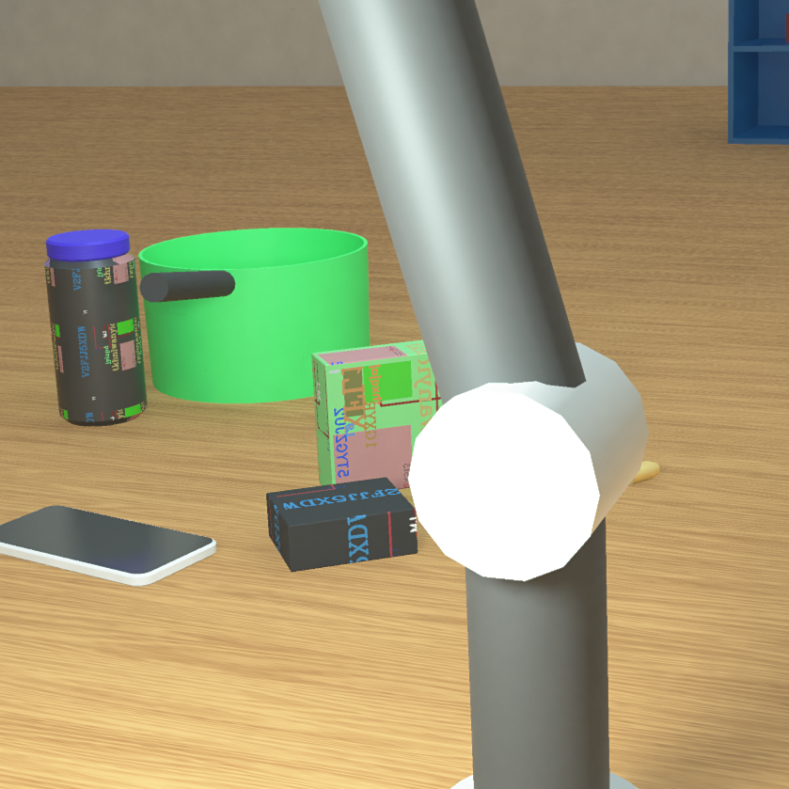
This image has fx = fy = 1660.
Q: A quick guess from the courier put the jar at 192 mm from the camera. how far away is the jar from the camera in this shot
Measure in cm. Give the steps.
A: Physical size ≈ 6.9 cm
Edges: (51, 332), (139, 324)
Apparent size = √((139 − 51)² + (332 − 324)²) = 88 px
Distance from the camera = focal length × physical size ÷ apparent size = 1660 × 6.9 ÷ 88 = 130.2 cm
